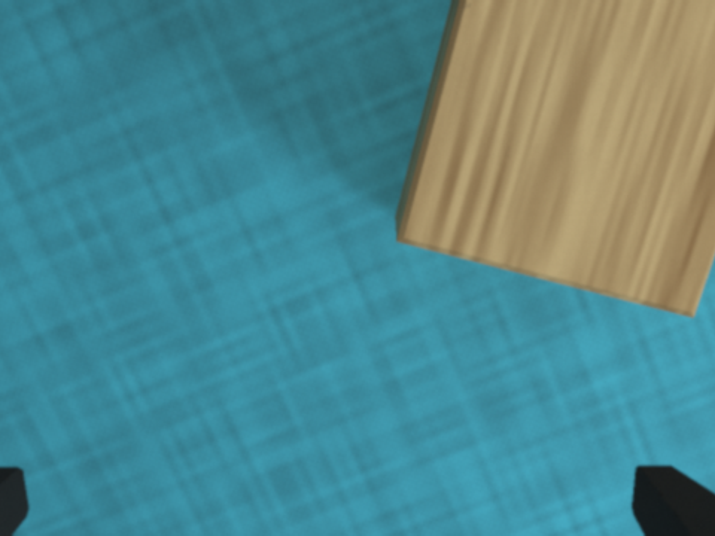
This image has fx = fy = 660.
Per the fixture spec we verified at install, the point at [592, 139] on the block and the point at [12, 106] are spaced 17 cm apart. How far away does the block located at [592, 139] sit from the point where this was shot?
roughly 13.4 cm
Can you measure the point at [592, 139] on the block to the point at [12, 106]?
17 cm
